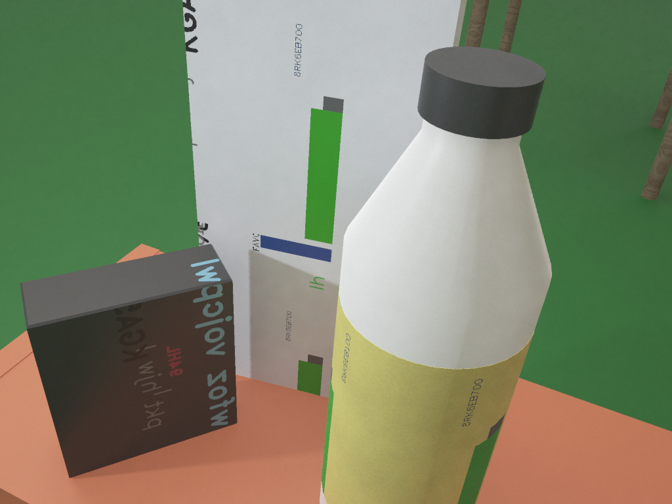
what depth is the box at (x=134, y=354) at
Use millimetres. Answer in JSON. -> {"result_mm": 240}
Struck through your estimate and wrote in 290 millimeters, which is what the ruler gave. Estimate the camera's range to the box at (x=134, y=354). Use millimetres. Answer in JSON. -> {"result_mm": 290}
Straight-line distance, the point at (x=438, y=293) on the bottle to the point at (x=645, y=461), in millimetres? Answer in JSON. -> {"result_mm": 232}
